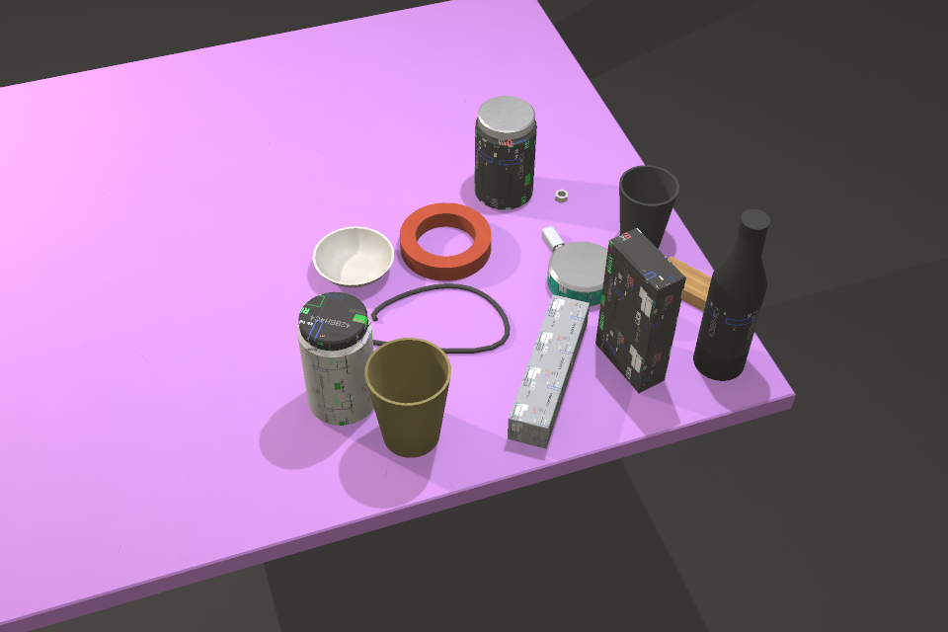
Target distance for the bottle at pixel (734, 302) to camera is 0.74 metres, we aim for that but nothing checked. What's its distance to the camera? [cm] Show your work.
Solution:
Real span ≈ 5.9 cm
Endpoints: (709, 287), (762, 302)
Apparent span = √((762 − 709)² + (302 − 287)²) = 55 px
Focal length ≈ 1200 px
Distance = focal length × real span / apparent span = 1200 × 5.9 / 55 = 128.7 cm
